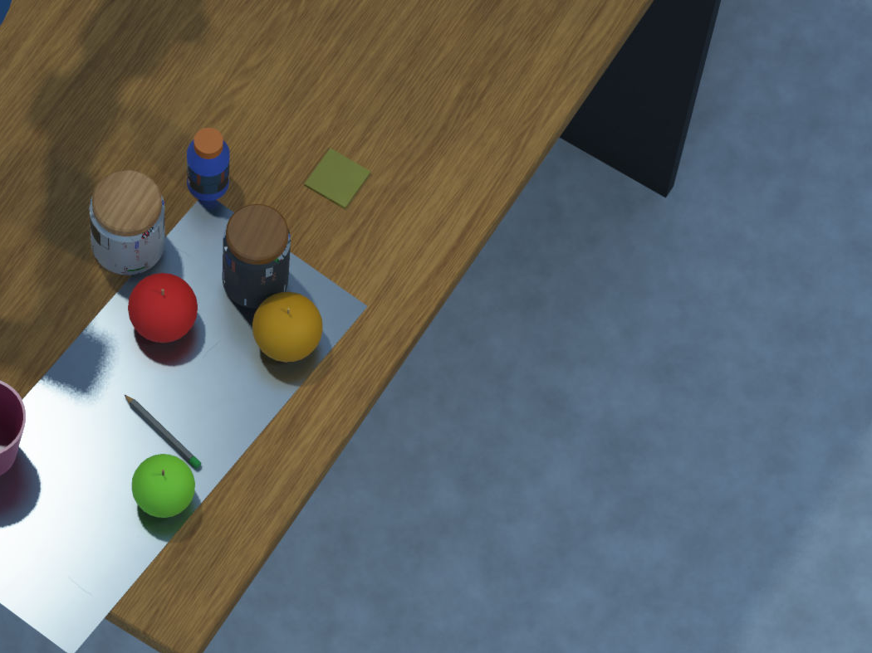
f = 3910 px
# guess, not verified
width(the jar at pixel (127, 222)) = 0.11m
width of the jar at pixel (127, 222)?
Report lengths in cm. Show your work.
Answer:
Depth ≈ 398.8 cm
Endpoints: (90, 222), (164, 222)
Span in pixels = 164 − 90 = 74 px
True span = depth × span in pixels ÷ focal length = 398.8 × 74 ÷ 3910 = 7.5 cm
